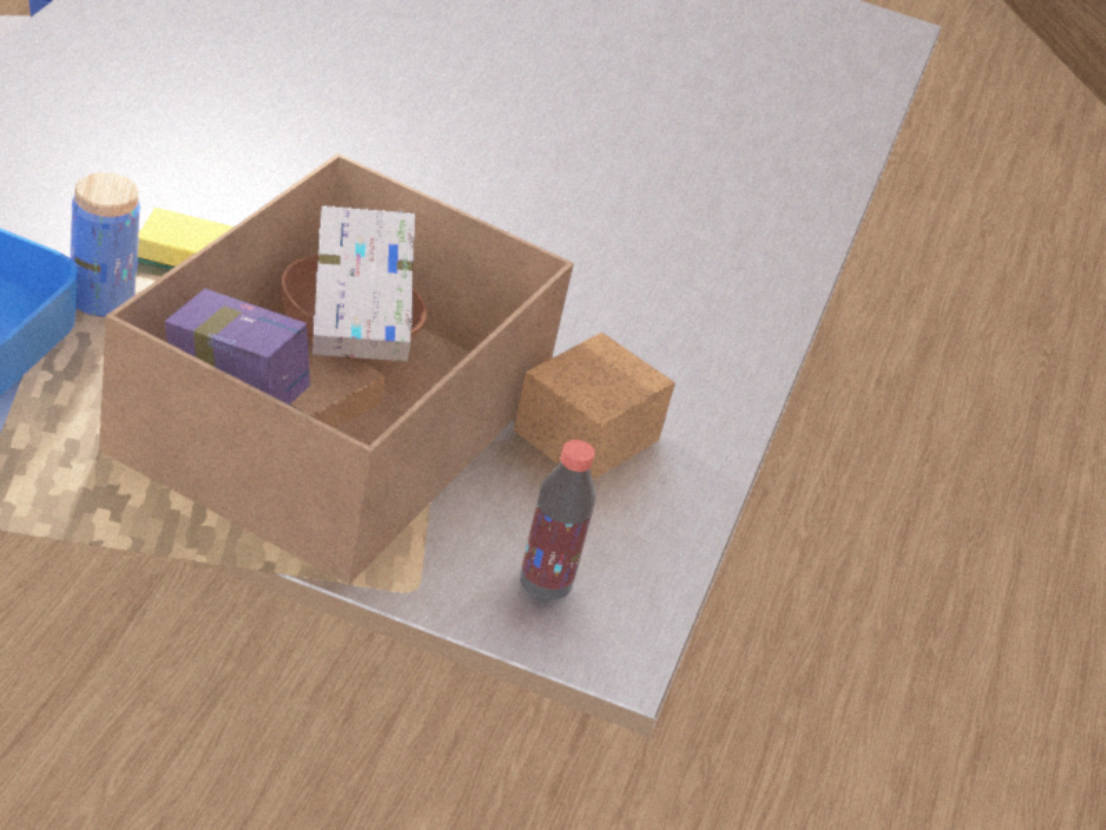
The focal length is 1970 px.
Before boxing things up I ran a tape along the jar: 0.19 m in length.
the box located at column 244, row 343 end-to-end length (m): 0.16
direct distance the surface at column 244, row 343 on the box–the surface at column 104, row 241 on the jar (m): 0.37
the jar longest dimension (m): 0.19
